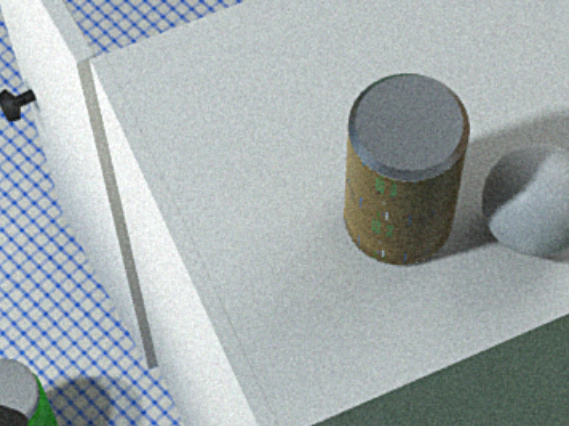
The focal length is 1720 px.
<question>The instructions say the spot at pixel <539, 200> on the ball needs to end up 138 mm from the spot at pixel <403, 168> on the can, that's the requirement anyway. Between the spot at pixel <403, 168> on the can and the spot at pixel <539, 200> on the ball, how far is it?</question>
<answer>100 mm.</answer>
